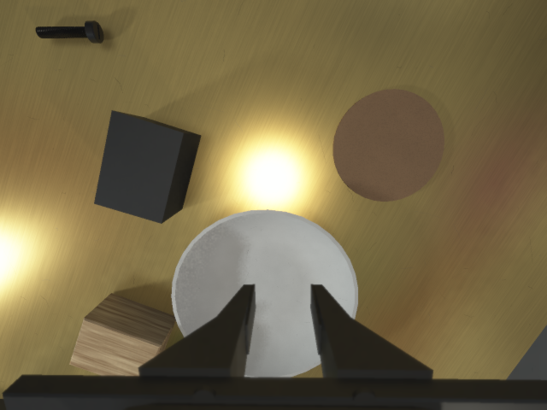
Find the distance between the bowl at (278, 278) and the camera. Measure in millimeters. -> Roughly 268 mm
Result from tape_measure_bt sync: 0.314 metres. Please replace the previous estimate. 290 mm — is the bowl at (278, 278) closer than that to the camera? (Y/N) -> N
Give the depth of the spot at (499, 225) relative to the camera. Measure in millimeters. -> Roughly 307 mm
